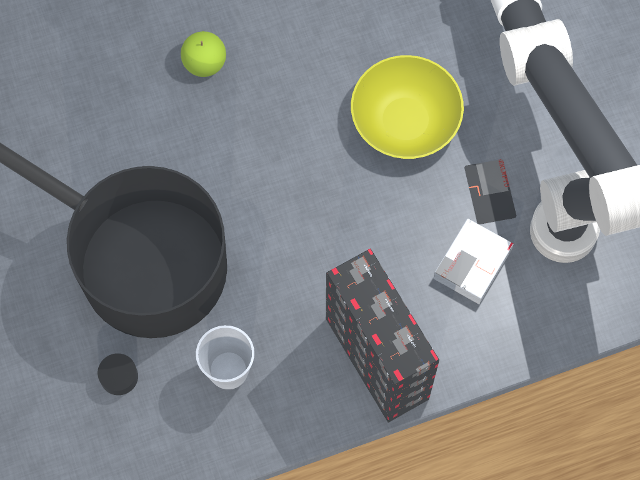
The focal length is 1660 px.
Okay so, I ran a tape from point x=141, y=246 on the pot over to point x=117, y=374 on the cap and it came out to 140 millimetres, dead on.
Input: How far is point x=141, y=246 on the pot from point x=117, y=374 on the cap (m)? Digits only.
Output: 0.14
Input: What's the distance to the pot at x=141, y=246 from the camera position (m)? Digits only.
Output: 1.69
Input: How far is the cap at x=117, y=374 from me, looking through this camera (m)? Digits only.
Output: 1.63
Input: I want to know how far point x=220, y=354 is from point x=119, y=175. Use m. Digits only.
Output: 0.2
